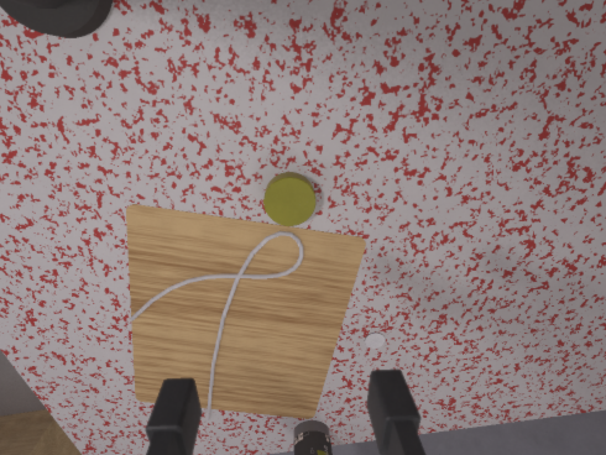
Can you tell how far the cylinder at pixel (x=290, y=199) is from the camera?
about 290 millimeters

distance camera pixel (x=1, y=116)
about 261 millimeters

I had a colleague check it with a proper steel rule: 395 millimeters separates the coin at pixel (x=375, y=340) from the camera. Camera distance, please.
395 millimeters

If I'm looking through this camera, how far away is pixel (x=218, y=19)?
about 241 millimeters

